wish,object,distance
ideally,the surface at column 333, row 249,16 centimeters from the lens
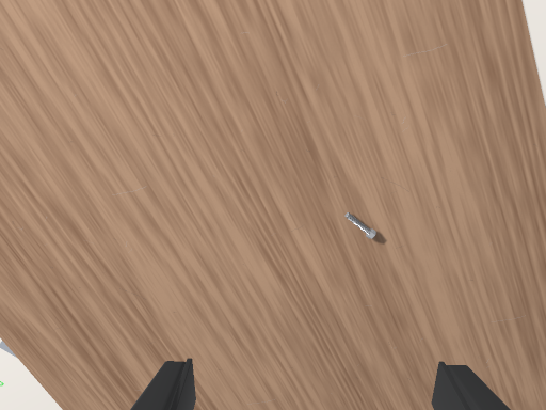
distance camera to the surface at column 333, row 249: 20 centimeters.
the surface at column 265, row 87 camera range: 18 centimeters.
